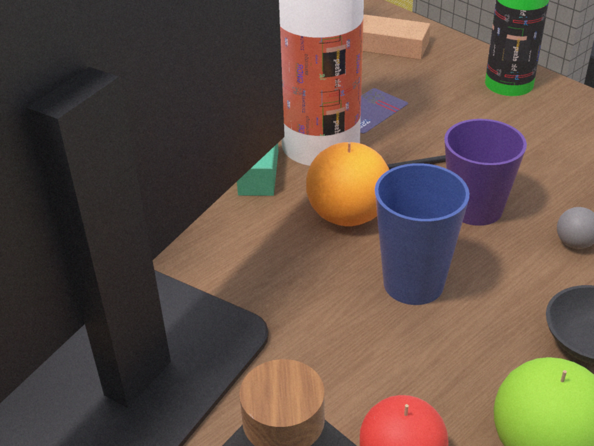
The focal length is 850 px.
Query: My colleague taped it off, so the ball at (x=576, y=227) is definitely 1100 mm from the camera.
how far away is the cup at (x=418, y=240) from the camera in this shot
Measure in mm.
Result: It's 977 mm away.
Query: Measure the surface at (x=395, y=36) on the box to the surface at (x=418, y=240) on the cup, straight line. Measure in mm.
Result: Straight line: 648 mm.
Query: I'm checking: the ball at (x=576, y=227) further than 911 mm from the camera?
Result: Yes
